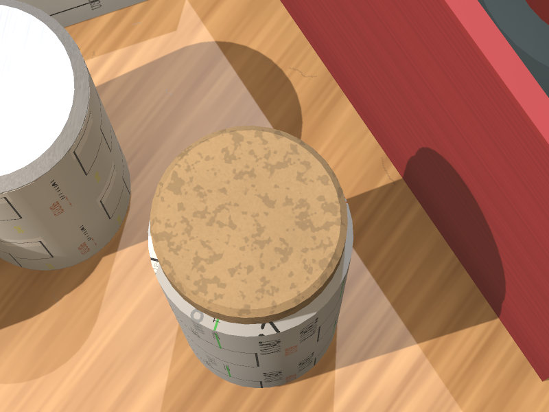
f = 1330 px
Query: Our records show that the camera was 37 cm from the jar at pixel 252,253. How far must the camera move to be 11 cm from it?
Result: 26 cm
